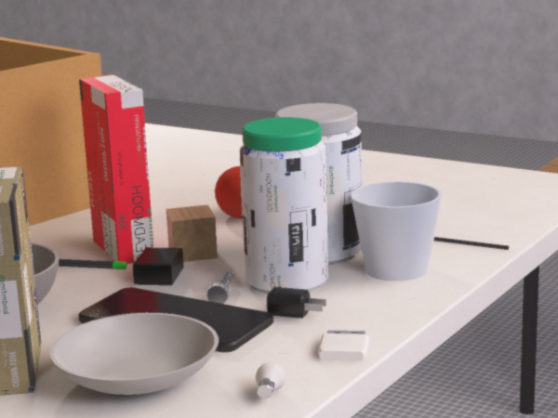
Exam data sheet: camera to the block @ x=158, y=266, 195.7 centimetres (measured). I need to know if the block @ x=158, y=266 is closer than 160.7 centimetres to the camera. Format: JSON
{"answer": false}

